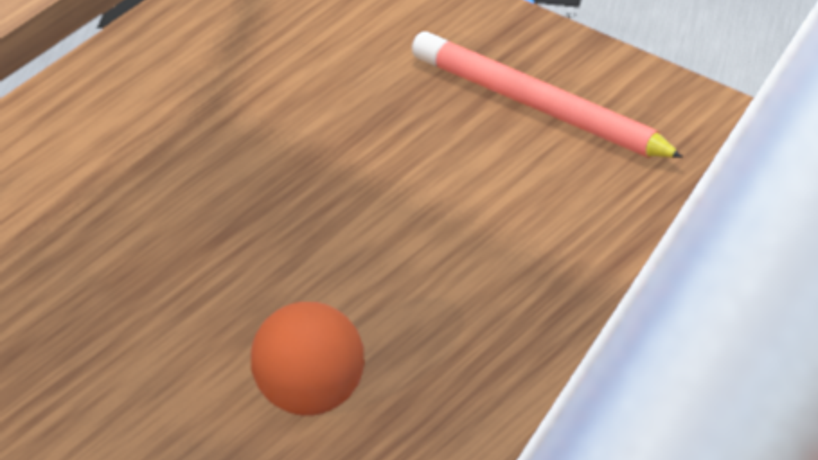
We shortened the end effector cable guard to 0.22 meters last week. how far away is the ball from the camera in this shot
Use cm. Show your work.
Actual size ≈ 3.9 cm
Opposite edges: (267, 398), (347, 318)
Apparent size = √((347 - 267)² + (398 - 318)²) = 113 px
Focal length ≈ 3600 px
Depth = focal length × actual size / apparent size = 3600 × 3.9 / 113 = 124.2 cm
